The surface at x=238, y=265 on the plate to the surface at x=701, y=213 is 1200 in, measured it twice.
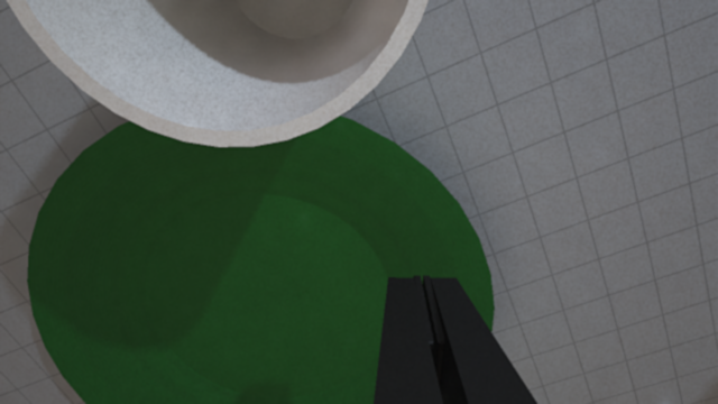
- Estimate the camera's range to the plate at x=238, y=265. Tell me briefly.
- 7.6 in or so.
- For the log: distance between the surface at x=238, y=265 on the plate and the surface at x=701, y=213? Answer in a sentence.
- About 7.7 in, going by the photo. Is 1200 in a typo?
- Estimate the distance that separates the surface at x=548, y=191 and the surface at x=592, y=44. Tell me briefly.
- Straight line: 2.2 in.
